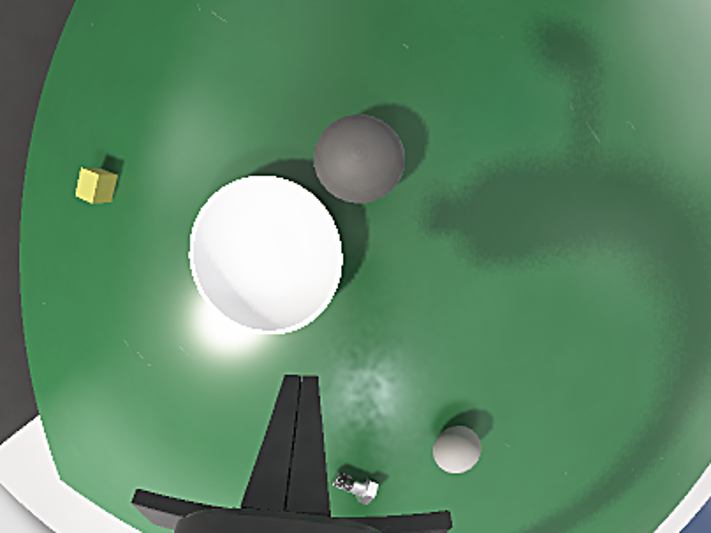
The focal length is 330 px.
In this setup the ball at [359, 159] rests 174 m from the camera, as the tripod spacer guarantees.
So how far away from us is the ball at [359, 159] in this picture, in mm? 174 m can't be right. It looks like about 174 mm.
